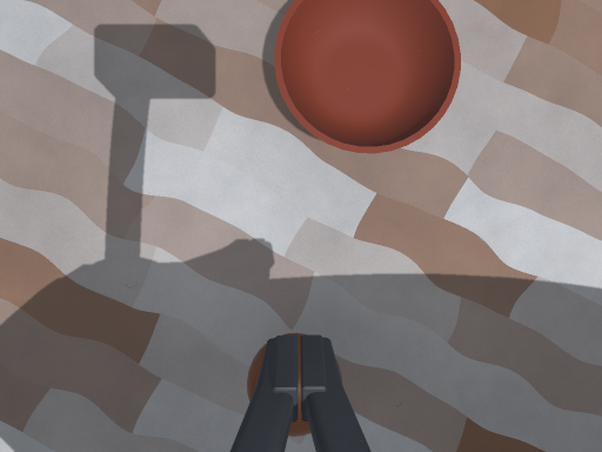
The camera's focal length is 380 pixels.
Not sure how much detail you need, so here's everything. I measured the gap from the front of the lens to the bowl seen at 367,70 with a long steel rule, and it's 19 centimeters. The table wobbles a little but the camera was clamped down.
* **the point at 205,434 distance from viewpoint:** 19 centimeters
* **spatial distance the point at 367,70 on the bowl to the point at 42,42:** 16 centimeters
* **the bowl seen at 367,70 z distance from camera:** 19 centimeters
